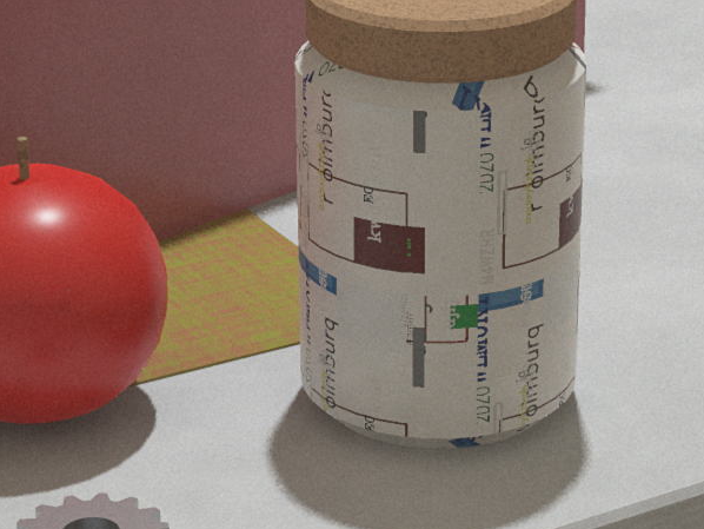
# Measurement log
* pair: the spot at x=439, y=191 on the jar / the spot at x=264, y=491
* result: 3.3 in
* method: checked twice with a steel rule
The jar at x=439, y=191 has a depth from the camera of 22.8 in.
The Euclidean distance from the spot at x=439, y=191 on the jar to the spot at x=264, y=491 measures 3.3 in.
